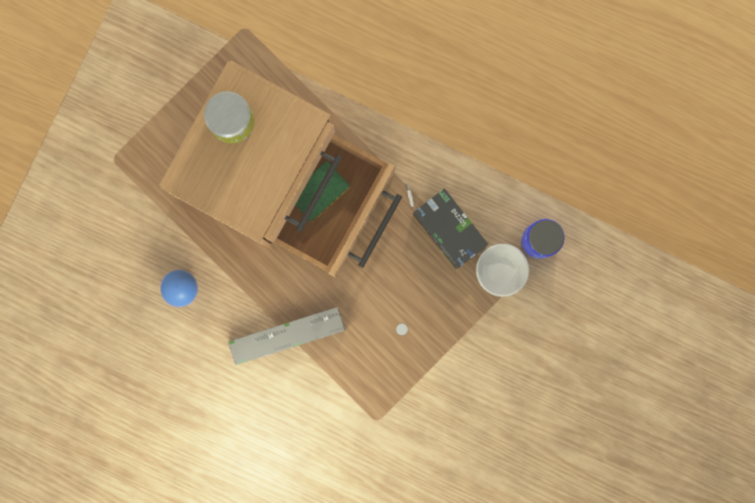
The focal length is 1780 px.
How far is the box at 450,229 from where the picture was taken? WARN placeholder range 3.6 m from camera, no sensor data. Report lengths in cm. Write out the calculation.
Actual span ≈ 7.1 cm
Edges: (434, 241), (466, 216)
Span in the image = √((466 − 434)² + (241 − 216)²) = 41 px
Depth = focal length × actual span / span in the image = 1780 × 7.1 / 41 = 308.2 cm
